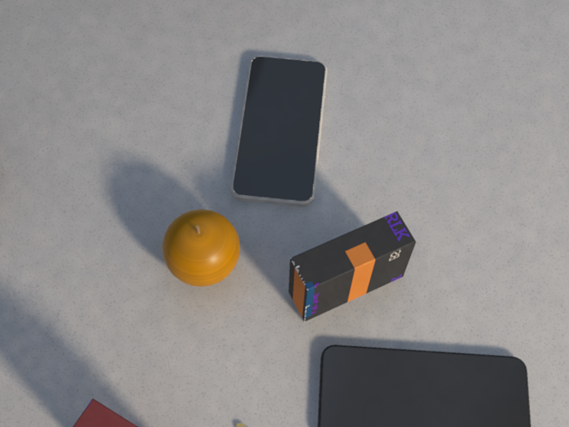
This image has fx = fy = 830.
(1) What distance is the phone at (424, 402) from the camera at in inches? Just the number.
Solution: 24.1
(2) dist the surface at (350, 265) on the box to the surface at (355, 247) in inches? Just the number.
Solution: 0.6
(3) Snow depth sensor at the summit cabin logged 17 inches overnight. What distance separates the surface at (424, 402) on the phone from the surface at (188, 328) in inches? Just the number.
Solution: 7.4
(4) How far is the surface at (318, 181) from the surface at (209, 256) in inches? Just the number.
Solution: 5.3
